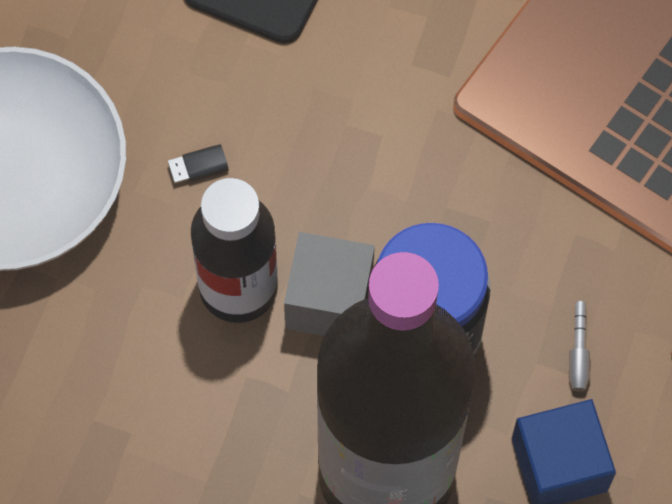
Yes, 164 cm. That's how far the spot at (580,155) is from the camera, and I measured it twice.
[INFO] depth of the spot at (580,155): 164 cm
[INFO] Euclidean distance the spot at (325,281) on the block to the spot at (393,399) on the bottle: 27 cm
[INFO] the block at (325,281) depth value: 156 cm
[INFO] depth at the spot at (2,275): 162 cm
